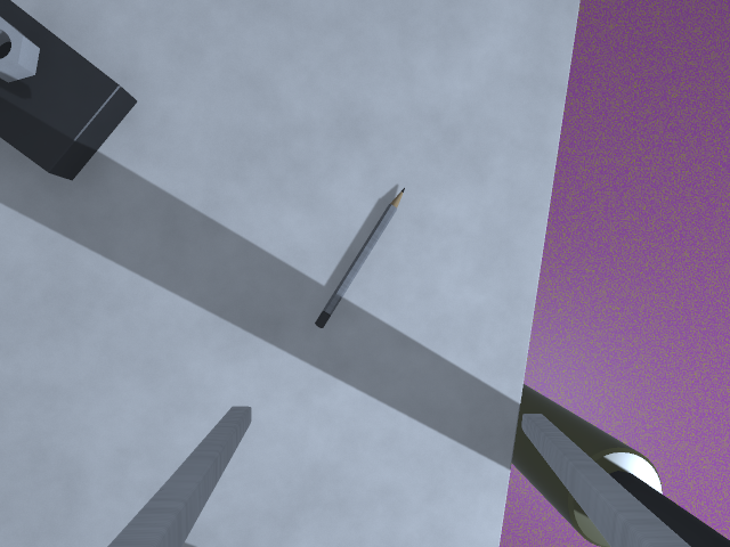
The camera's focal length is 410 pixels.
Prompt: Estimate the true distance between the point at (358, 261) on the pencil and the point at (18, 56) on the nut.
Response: 10.5 inches.

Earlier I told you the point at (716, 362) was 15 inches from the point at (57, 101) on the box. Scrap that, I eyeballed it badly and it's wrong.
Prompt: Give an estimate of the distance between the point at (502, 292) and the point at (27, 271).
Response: 15.1 inches.

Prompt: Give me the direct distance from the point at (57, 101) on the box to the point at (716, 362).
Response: 58.7 inches.

